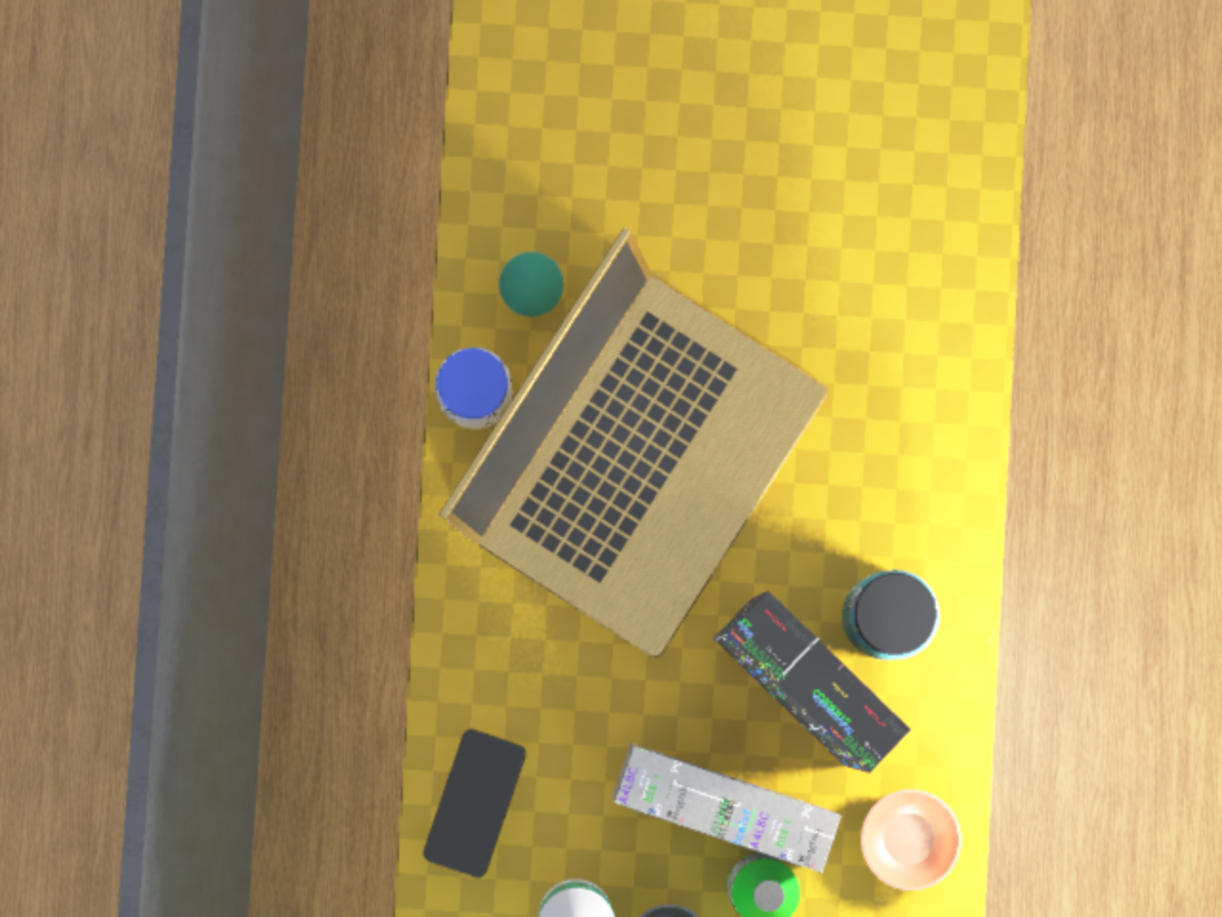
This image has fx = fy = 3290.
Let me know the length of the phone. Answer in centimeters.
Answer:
14cm.
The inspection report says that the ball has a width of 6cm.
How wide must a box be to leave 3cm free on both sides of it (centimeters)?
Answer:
12cm.
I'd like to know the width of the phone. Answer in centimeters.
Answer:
6cm.
